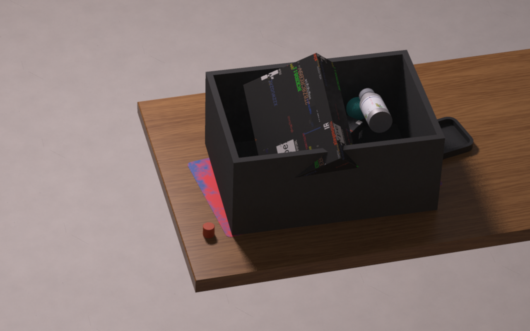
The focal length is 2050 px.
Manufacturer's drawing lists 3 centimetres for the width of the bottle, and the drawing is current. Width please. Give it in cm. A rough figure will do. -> 3 centimetres
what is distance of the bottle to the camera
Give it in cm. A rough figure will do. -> 265 centimetres from the camera.
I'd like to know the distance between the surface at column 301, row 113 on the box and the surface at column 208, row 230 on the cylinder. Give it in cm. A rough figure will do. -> 19 centimetres
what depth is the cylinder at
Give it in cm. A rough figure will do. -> That's 261 centimetres.
